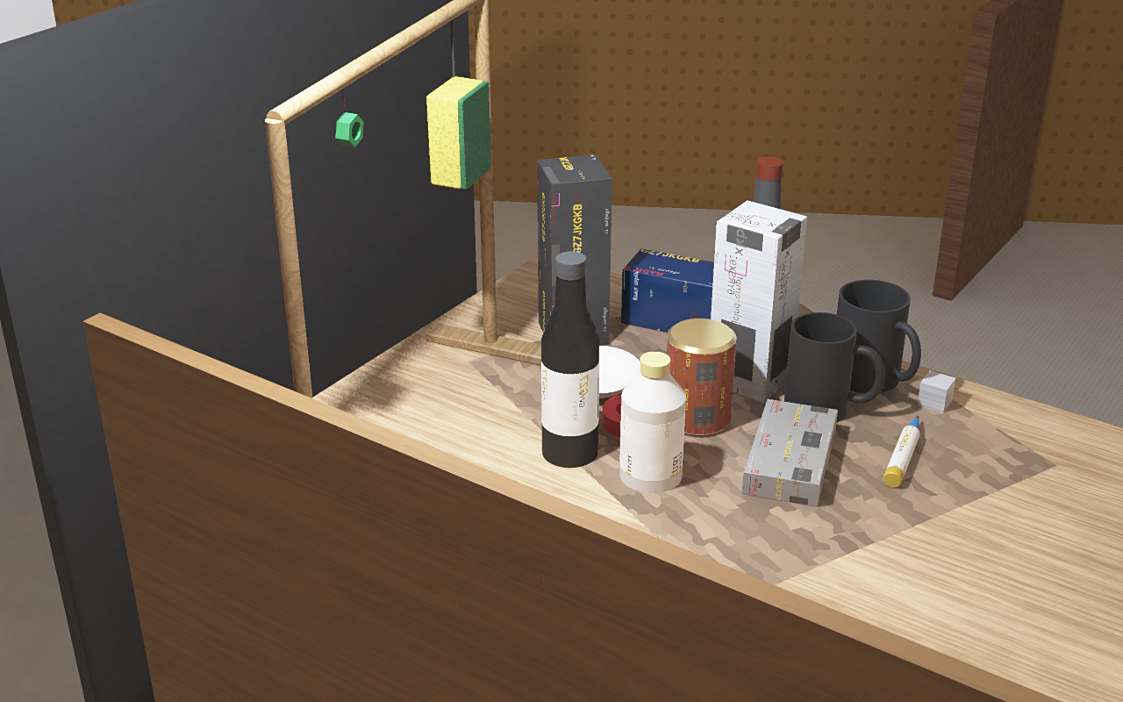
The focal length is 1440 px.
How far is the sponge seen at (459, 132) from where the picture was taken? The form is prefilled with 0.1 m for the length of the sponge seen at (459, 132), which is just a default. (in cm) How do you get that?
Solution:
True size ≈ 11.2 cm
Edges: (457, 77), (460, 187)
Apparent size = √((460 − 457)² + (187 − 77)²) = 110 px
Distance from the camera = focal length × true size / apparent size = 1440 × 11.2 / 110 = 146.6 cm
